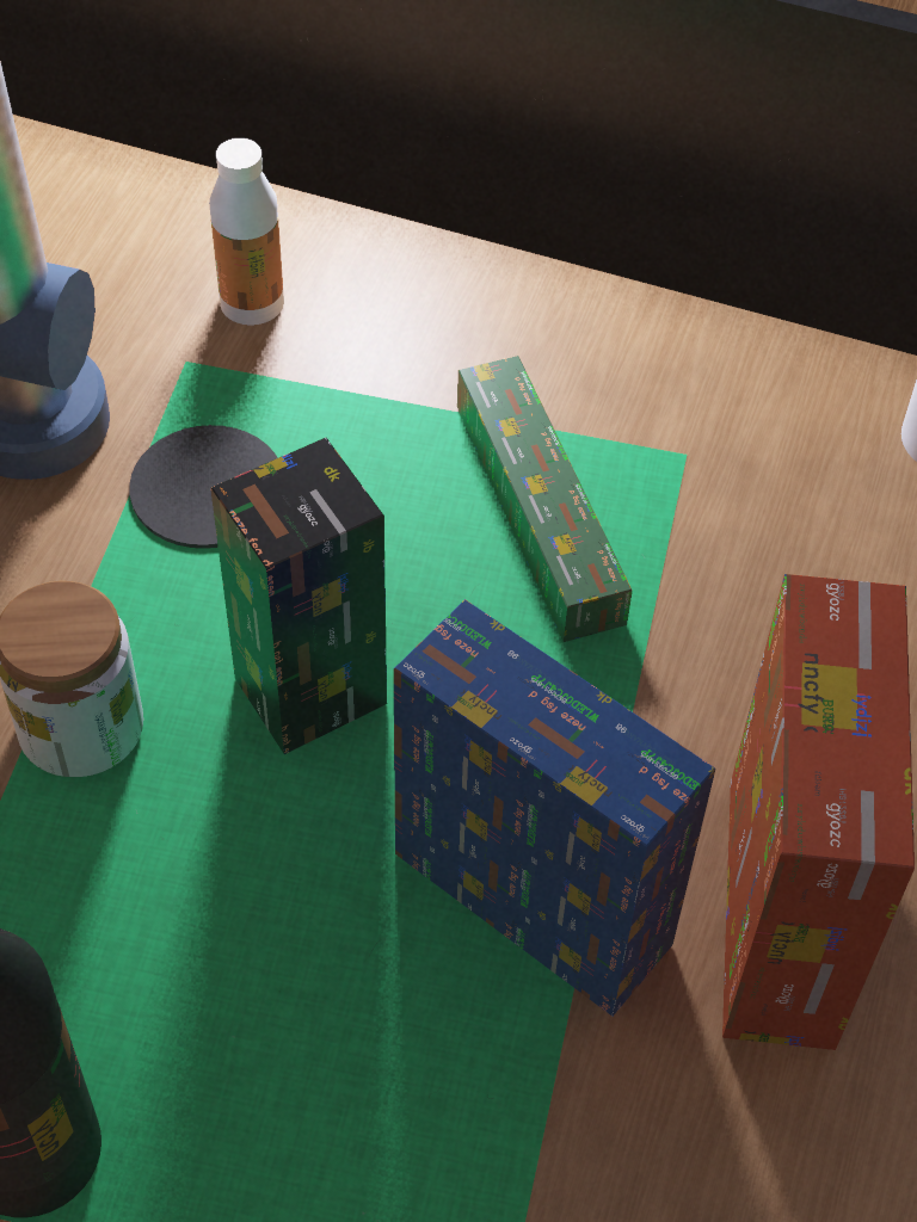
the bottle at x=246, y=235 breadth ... 4.5 cm.
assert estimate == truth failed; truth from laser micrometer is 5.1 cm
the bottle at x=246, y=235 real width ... 5.1 cm.
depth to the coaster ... 150.6 cm.
